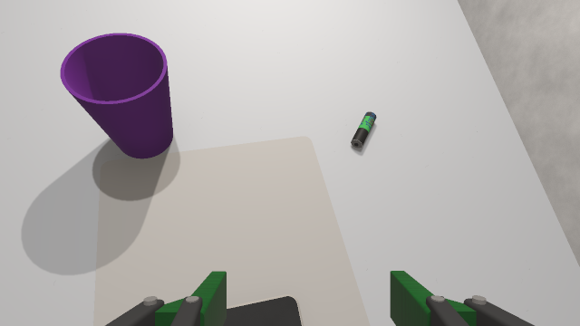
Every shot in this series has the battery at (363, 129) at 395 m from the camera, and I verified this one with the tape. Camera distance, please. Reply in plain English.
I think there's been a mix-up: it looks like 395 millimeters, not 395 m.

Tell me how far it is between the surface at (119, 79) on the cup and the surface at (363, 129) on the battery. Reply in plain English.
About 269 millimeters.

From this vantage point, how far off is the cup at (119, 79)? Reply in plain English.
Roughly 334 millimeters.

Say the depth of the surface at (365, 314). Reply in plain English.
It's about 304 millimeters away.

